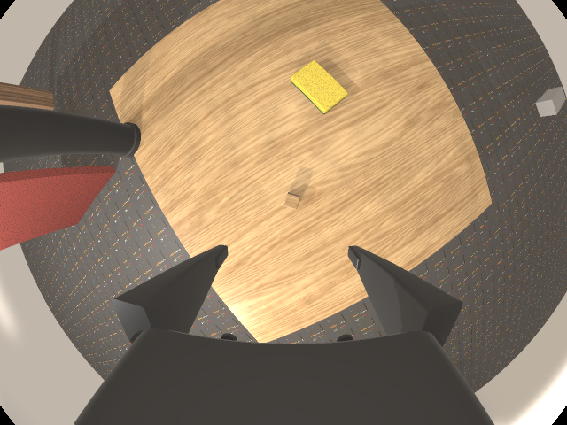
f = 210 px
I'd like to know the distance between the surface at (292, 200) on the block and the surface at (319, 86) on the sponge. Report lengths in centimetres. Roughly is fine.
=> 23
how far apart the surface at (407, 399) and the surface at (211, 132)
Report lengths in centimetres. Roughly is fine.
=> 48
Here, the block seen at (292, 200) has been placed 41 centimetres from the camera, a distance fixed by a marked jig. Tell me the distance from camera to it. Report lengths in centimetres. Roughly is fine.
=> 41
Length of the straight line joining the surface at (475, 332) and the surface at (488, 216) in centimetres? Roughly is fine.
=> 132
